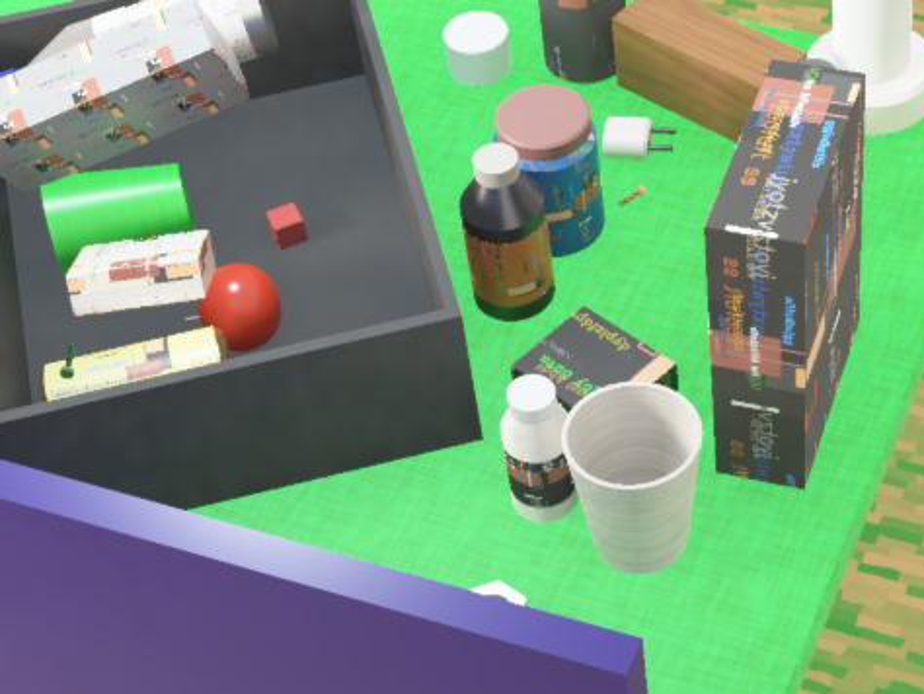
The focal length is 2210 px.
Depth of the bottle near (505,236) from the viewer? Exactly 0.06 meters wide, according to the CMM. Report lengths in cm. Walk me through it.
True size ≈ 6.0 cm (your figure)
Edges: (464, 239), (547, 225)
Size in the image = √((547 - 464)² + (239 - 225)²) = 84 px
Distance = focal length × true size / size in the image = 2210 × 6.0 / 84 = 157.9 cm
